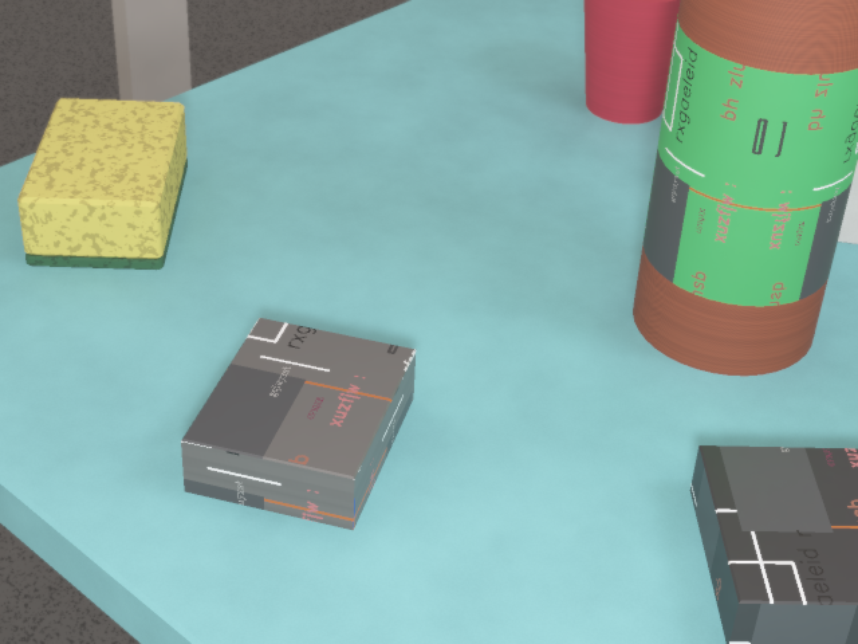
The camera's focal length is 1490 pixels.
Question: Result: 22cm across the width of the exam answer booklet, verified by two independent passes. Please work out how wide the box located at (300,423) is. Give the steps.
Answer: Depth ≈ 62.5 cm
Edges: (208, 399), (393, 442)
Span in the image = √((393 - 208)² + (442 - 399)²) = 190 px
Physical span = depth × span in the image / focal length = 62.5 × 190 / 1490 = 8.0 cm
